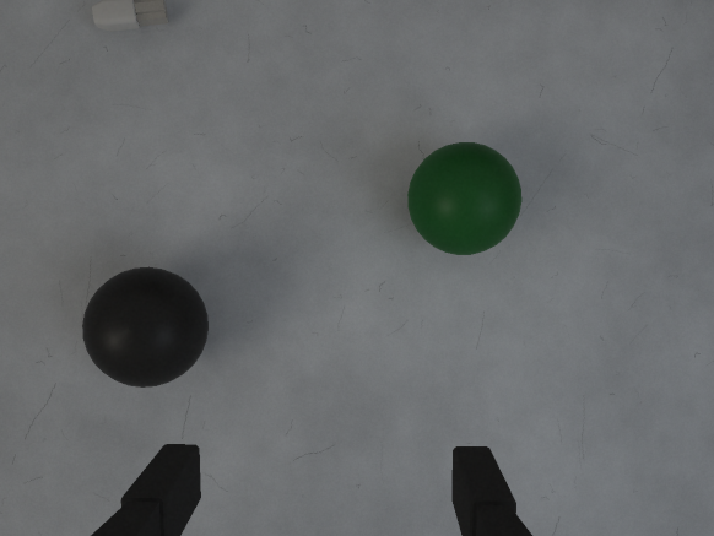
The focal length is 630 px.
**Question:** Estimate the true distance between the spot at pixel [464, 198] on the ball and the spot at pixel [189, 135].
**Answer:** 151 mm

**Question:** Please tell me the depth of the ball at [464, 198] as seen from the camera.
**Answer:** 291 mm

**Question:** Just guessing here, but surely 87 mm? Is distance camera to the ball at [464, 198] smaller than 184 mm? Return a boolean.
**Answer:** False

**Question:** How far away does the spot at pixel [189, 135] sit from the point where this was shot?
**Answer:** 336 mm

